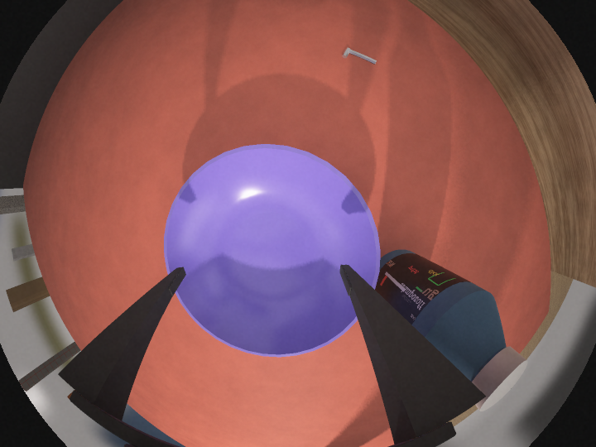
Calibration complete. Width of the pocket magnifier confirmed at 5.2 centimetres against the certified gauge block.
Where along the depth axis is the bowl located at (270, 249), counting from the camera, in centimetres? Around 16.8 centimetres.
